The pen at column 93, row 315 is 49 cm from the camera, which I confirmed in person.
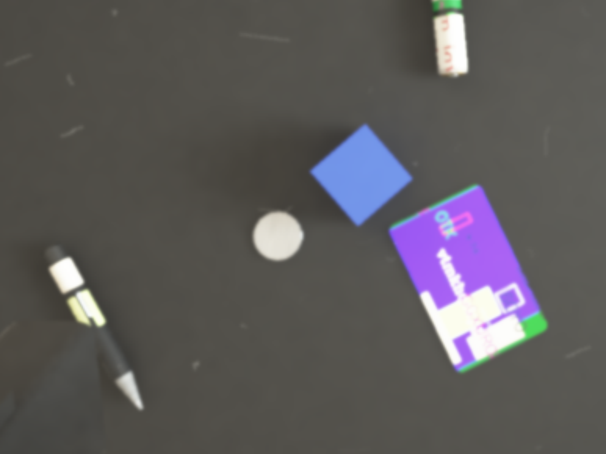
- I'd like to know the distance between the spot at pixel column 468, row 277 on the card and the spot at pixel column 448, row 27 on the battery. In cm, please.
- 17 cm
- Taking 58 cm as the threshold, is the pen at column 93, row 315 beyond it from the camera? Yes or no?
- no
